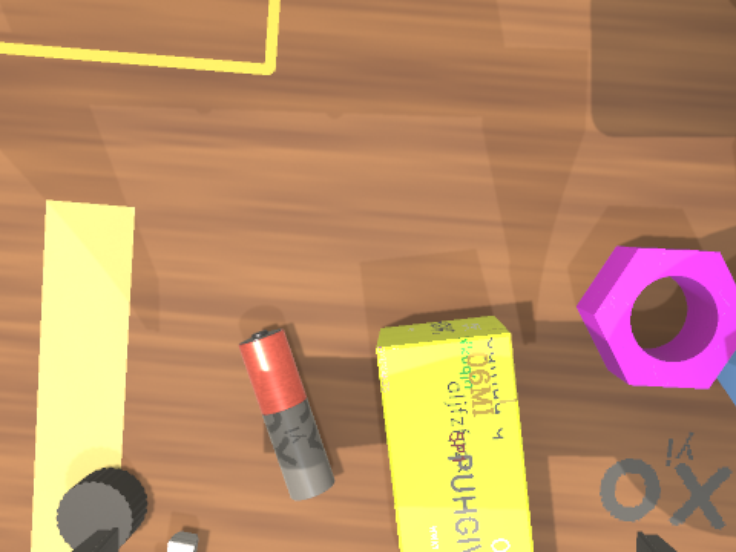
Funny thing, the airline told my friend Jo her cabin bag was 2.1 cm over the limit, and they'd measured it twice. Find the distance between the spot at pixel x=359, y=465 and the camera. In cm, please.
21.3 cm.
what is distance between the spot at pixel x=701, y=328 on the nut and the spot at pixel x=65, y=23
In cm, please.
21.1 cm.
